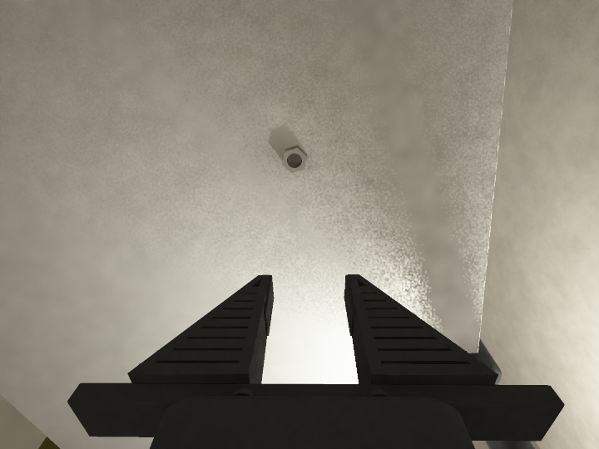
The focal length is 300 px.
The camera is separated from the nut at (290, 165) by 344 mm.
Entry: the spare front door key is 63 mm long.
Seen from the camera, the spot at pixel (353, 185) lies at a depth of 364 mm.
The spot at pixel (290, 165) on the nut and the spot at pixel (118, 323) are 378 mm apart.
